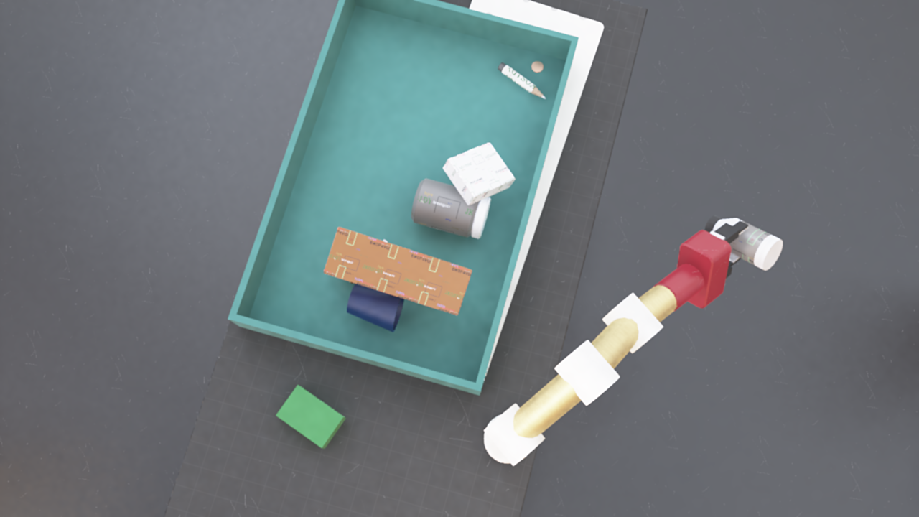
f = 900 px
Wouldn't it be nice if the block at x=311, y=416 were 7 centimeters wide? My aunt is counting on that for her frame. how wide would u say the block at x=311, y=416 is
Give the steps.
Depth ≈ 138.3 cm
Edge pixels: (300, 432), (321, 401)
Span in pixels = sqrt((321 - 300)^2 + (432 - 401)^2) = 37 px
Physical span = depth * span in pixels / focal length = 138.3 * 37 / 900 = 5.7 cm
